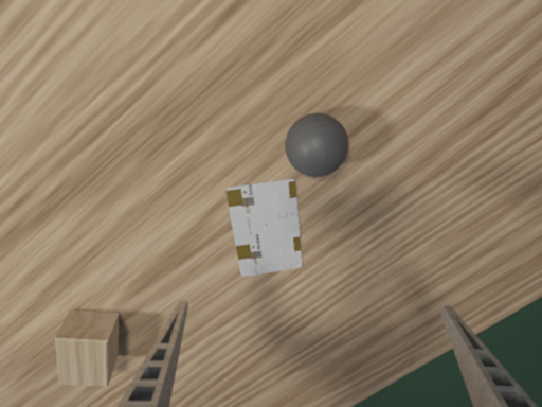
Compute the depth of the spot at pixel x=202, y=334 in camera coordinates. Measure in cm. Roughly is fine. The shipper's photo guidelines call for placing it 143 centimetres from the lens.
About 34 centimetres.
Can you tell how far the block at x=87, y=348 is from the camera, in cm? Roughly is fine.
About 28 centimetres.
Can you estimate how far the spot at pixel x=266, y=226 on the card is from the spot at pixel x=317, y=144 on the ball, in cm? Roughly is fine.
About 9 centimetres.
